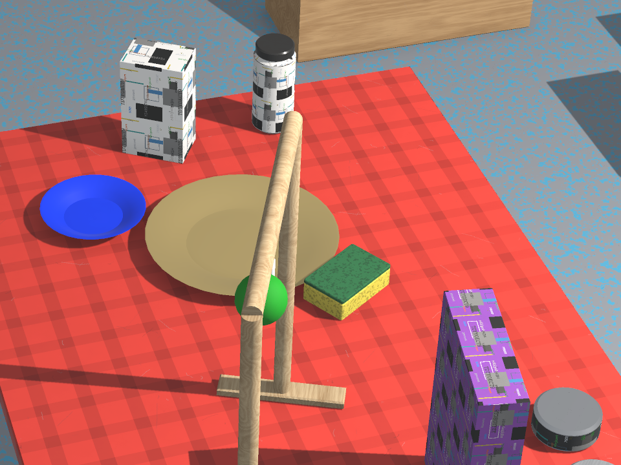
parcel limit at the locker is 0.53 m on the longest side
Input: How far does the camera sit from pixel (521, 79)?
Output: 4.2 m.
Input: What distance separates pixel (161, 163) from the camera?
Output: 2.7 m.
